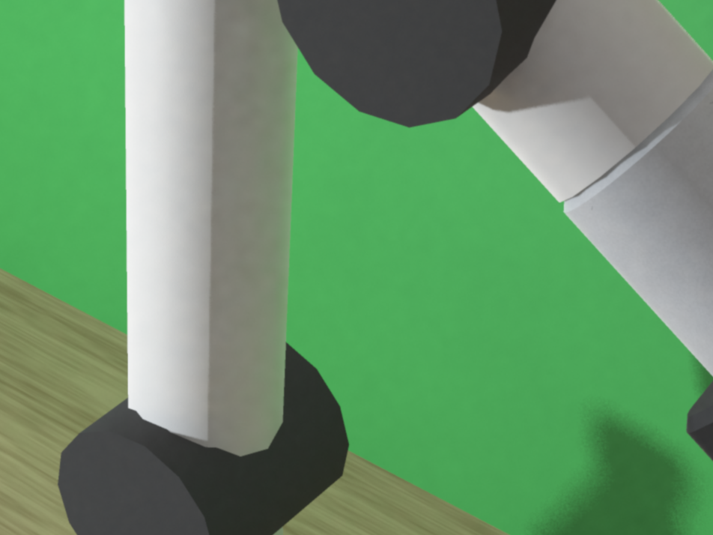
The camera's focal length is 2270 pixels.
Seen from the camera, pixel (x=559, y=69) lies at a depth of 60.1 centimetres.
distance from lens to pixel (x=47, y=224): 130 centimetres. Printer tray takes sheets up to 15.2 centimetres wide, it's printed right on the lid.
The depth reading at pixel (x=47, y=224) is 130 centimetres.
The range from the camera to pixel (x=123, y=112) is 120.6 centimetres.
